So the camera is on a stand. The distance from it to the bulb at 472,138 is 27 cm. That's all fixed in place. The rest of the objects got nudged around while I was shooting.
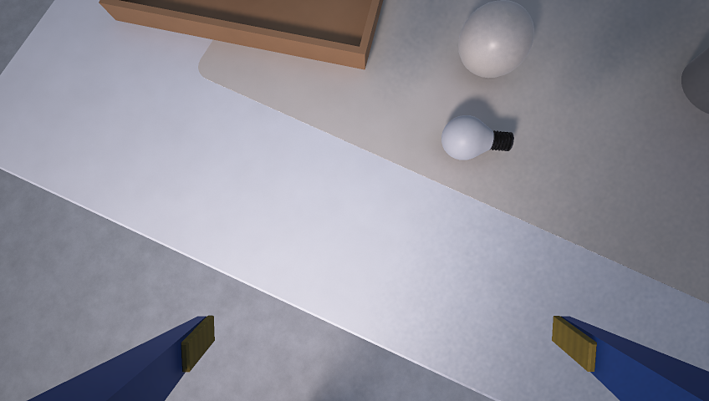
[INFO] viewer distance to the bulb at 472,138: 27 cm.
